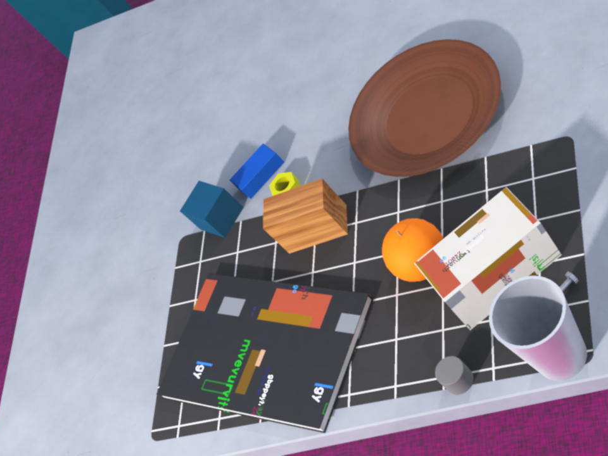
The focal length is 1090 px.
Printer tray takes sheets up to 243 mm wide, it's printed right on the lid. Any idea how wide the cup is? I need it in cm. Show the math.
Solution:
Depth ≈ 97.7 cm
Edge pixels: (519, 357), (565, 298)
Apparent size = √((565 - 519)² + (357 - 298)²) = 75 px
Actual size = depth · apparent size / focal length = 97.7 · 75 / 1090 = 6.7 cm
